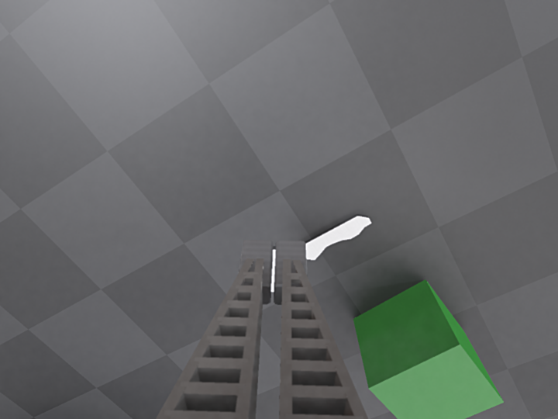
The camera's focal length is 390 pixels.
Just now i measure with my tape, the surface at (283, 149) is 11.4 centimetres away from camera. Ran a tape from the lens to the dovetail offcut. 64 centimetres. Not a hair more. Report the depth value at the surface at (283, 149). 11.4 centimetres
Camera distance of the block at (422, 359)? 11.1 centimetres
